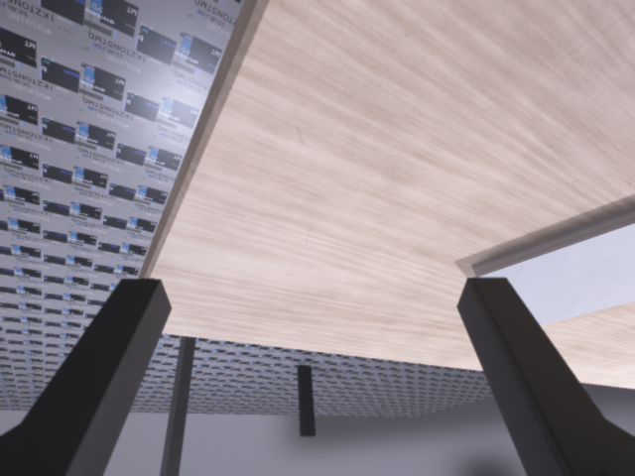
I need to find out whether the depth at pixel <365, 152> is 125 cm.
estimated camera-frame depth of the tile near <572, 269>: 17 cm
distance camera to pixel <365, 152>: 11 cm
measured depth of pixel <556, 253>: 16 cm
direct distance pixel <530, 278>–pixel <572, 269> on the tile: 2 cm
